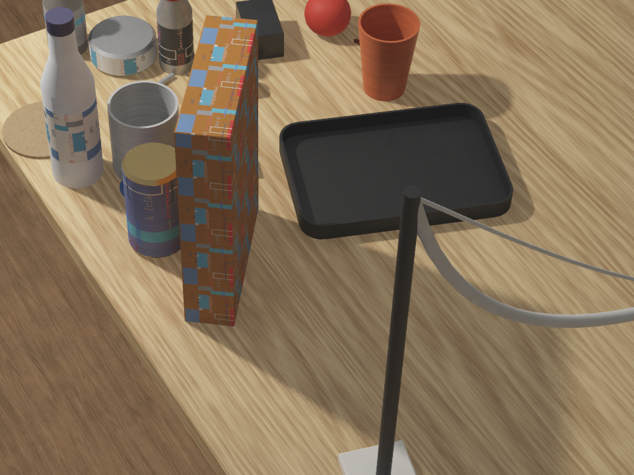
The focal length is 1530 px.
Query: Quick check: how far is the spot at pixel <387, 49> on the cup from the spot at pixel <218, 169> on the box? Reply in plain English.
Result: They're about 1.4 ft apart.
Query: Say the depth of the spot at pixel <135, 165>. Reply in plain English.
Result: About 5.3 ft.
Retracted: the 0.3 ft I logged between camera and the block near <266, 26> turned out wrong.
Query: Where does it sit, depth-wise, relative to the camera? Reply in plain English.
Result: That's 6.3 ft.
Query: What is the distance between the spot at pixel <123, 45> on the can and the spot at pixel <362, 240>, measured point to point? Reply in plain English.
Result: About 1.4 ft apart.
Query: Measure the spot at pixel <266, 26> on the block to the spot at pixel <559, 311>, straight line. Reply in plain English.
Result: It comes to 1.8 ft.
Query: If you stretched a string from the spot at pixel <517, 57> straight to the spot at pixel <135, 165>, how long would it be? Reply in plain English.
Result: roughly 1.9 ft
